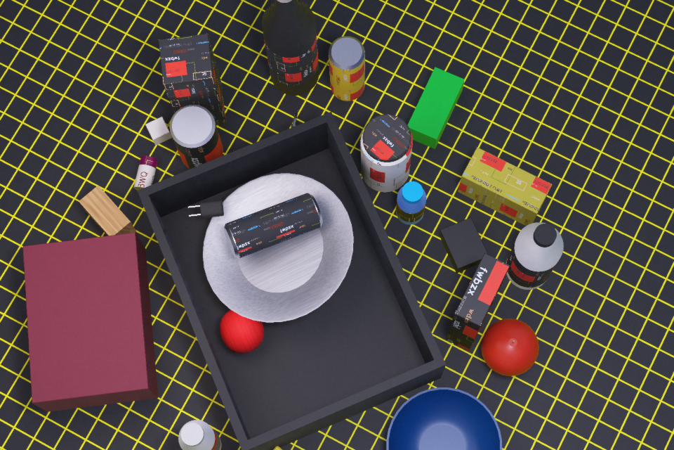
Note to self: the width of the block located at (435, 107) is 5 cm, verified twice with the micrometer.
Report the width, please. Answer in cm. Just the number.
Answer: 5
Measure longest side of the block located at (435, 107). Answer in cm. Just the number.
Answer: 11
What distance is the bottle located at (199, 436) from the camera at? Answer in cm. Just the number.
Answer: 168
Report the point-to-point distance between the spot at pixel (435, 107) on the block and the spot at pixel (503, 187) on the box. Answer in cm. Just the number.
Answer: 16
